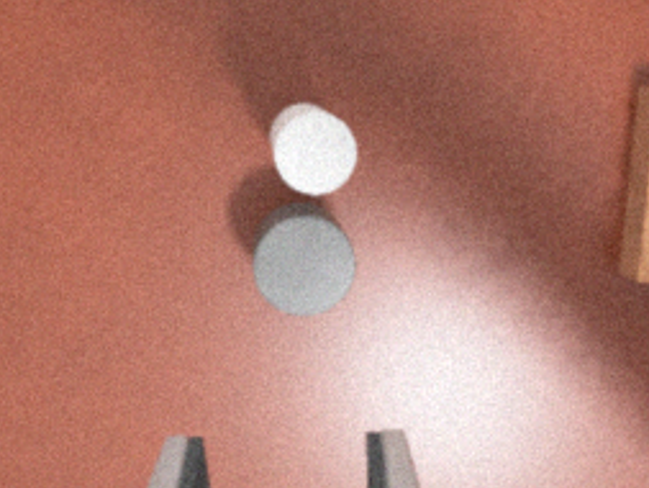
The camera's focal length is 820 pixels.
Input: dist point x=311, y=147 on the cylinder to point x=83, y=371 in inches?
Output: 7.8
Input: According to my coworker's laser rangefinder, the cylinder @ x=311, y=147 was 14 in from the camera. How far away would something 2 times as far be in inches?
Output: 28
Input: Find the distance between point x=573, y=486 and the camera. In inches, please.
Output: 19.7
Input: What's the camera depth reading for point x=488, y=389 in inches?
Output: 19
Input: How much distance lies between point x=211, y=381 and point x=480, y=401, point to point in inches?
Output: 6.2
